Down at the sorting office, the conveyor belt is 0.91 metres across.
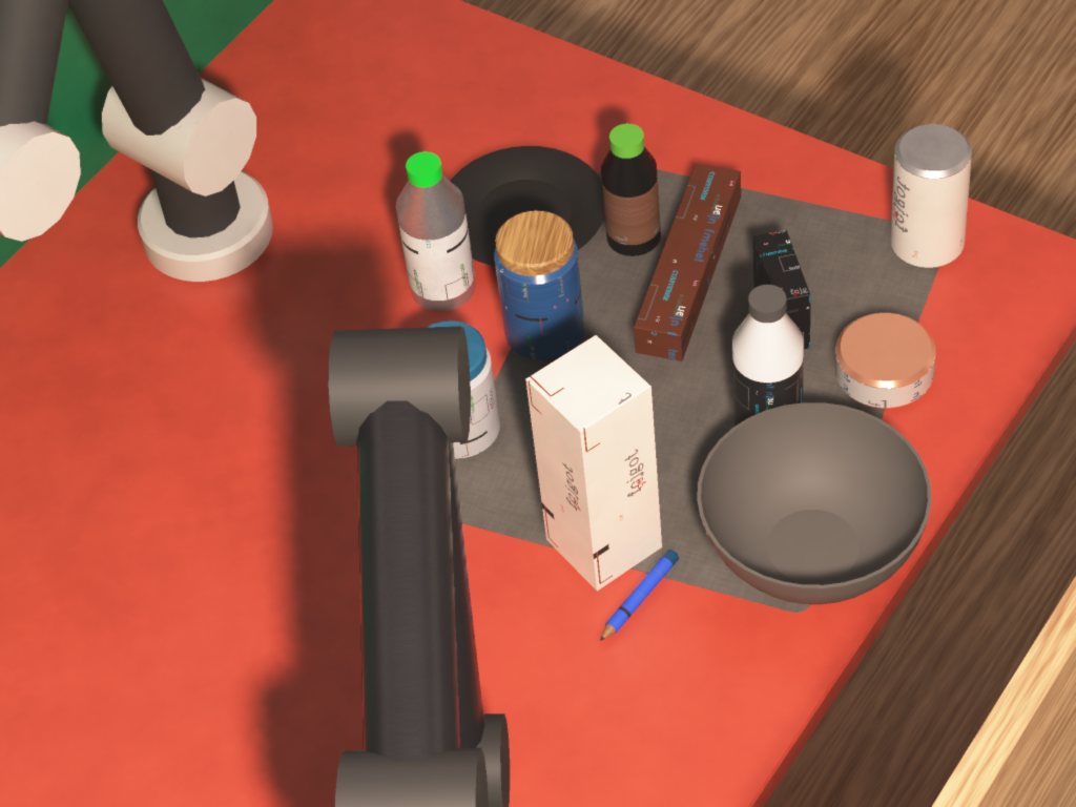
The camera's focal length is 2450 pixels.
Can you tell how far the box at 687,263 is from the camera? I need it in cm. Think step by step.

Physical size ≈ 4.9 cm
Edges: (662, 252), (714, 271)
Size in the image = √((714 - 662)² + (271 - 252)²) = 55 px
Distance = focal length × physical size / size in the image = 2450 × 4.9 / 55 = 218.3 cm
